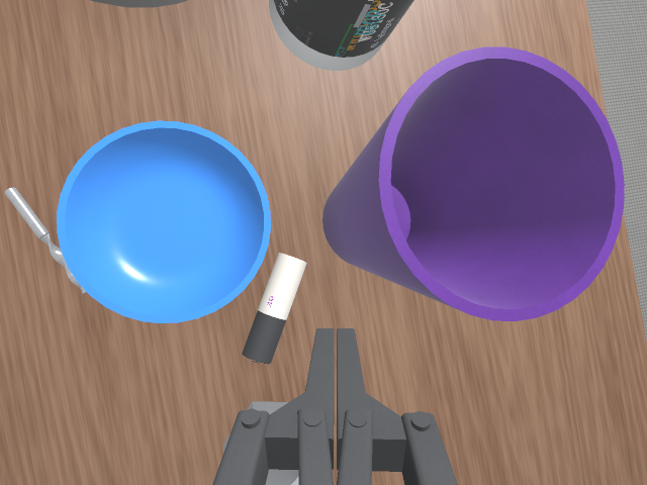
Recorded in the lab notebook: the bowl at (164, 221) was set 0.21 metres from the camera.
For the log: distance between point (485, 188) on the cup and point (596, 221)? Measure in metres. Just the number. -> 0.05
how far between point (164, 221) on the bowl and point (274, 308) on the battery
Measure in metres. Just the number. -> 0.07
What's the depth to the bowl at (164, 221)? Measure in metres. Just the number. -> 0.21
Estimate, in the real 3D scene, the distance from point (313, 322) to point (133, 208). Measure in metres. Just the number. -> 0.11
